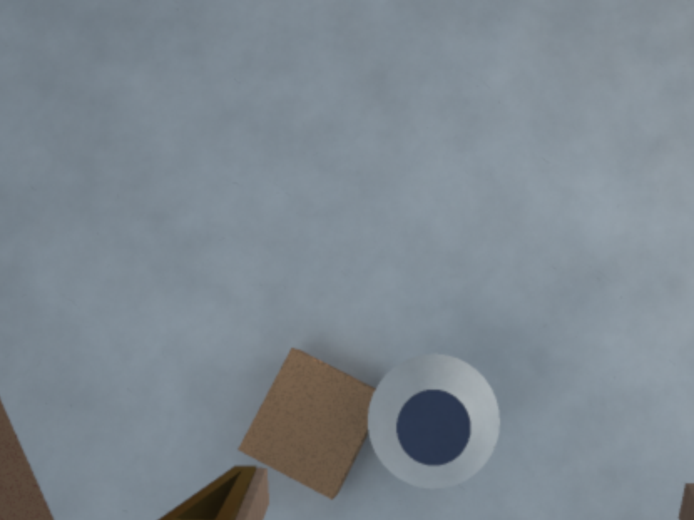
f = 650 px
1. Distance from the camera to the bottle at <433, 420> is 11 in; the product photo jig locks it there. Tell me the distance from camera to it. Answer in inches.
11 in.
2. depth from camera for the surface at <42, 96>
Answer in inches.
22.2 in.
